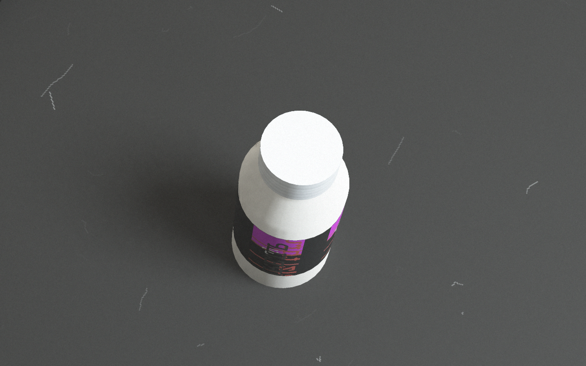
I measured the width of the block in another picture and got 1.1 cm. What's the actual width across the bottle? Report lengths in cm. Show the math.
Depth ≈ 44.2 cm
Edges: (237, 186), (342, 212)
Span in the image = √((342 − 237)² + (212 − 186)²) = 108 px
Focal length ≈ 1170 px
Actual span = depth × span in the image / focal length = 44.2 × 108 / 1170 = 4.1 cm
